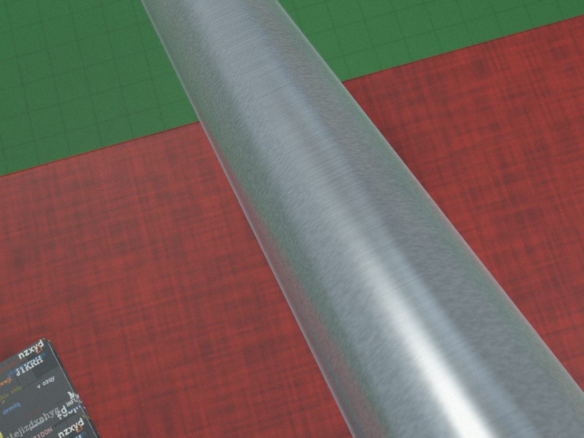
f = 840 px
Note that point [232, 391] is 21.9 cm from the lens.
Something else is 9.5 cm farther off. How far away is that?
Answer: 31.4 cm.
